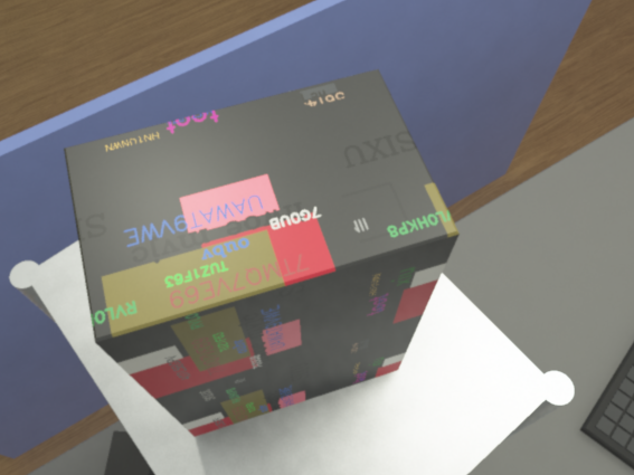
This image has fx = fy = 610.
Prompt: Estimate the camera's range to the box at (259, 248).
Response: 17.3 cm

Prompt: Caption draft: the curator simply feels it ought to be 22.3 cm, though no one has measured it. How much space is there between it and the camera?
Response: 17.3 cm

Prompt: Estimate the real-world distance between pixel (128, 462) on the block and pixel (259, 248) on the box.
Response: 56.7 cm

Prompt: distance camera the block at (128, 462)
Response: 65.2 cm

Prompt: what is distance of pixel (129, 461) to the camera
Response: 65.2 cm

